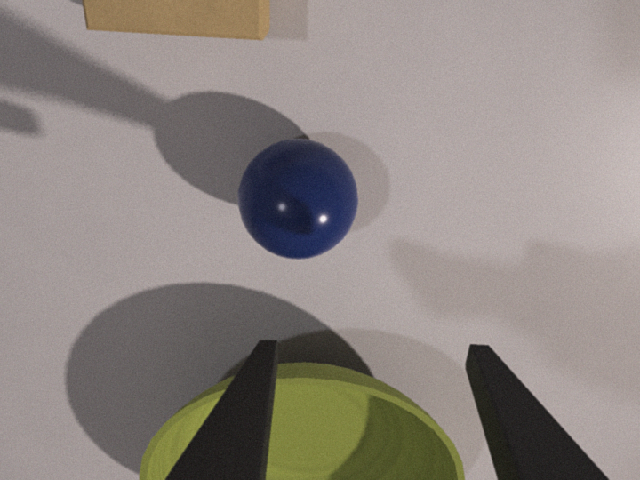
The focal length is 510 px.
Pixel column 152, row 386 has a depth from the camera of 23.8 centimeters.
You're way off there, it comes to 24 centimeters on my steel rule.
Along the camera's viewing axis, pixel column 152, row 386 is 24 centimeters out.
